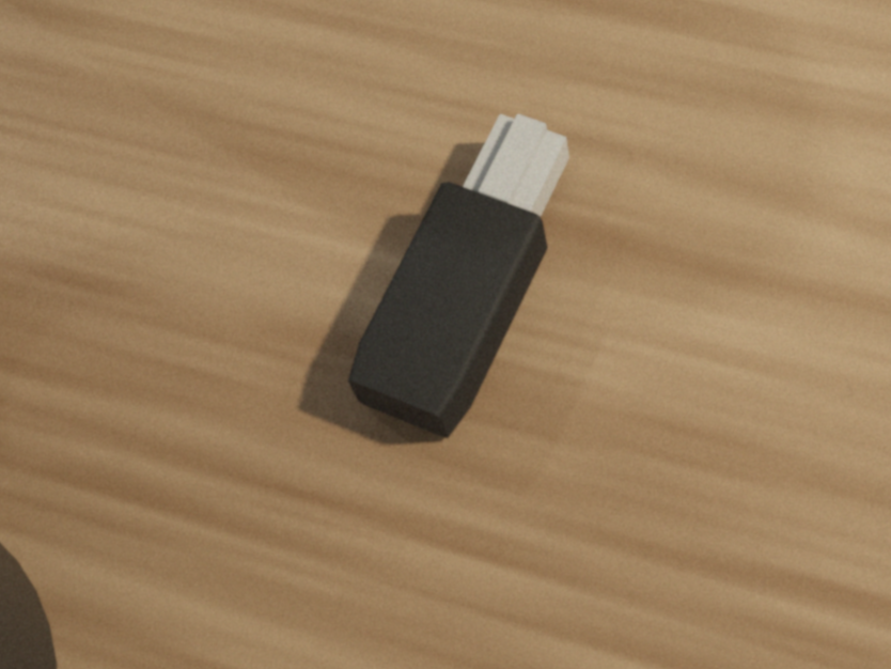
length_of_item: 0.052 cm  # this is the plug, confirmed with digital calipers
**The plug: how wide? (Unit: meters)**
0.019 m

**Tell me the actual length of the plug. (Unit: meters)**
Roughly 0.052 m. The 0.052 cm figure must have the wrong number or unit.

